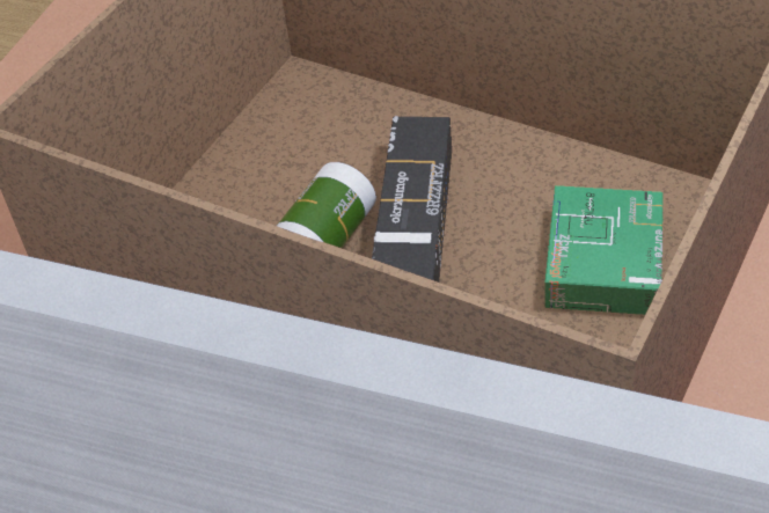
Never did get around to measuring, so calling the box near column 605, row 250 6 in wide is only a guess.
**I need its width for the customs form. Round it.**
roughly 3 in

